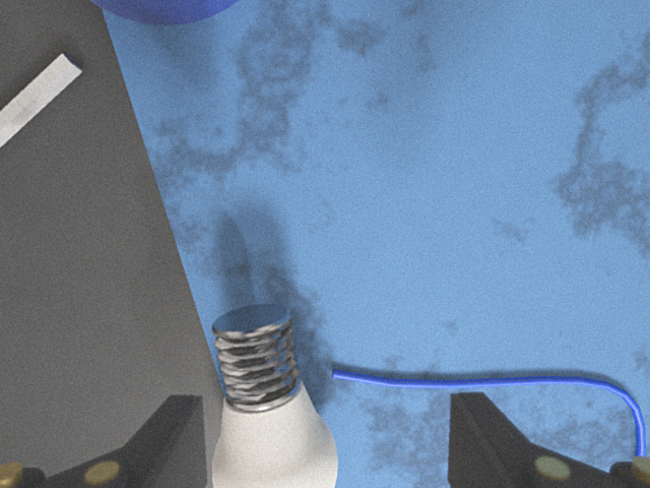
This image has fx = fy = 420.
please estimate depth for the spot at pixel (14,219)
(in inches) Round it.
around 6 inches

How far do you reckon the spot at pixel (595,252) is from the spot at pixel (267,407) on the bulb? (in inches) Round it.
around 5 inches

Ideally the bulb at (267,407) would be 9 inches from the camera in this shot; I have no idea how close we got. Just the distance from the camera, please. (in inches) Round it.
around 5 inches

